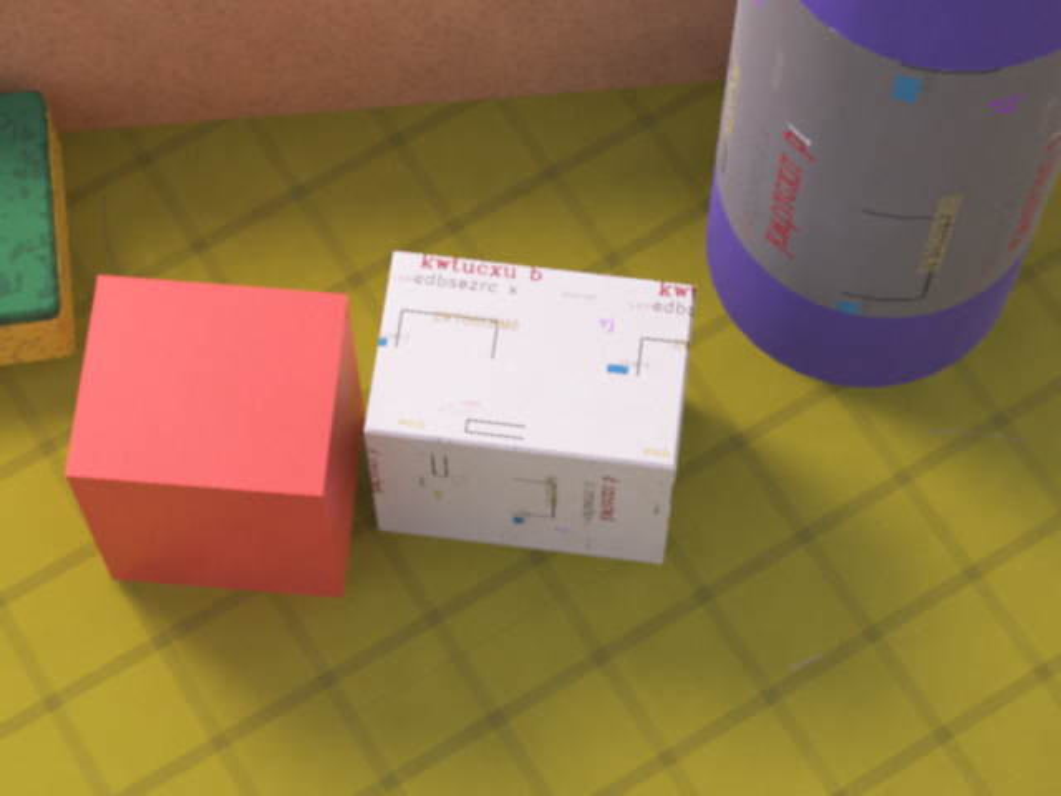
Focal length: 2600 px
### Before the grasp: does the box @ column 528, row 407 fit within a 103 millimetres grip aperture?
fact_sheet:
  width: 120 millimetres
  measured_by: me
No.

